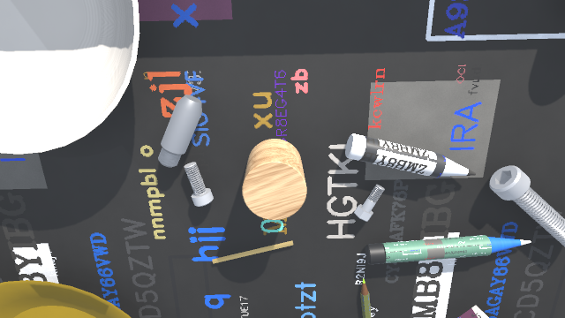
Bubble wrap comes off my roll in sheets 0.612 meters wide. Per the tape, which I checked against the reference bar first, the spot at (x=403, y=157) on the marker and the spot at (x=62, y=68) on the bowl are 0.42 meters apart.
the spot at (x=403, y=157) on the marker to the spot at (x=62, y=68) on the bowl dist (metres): 0.42
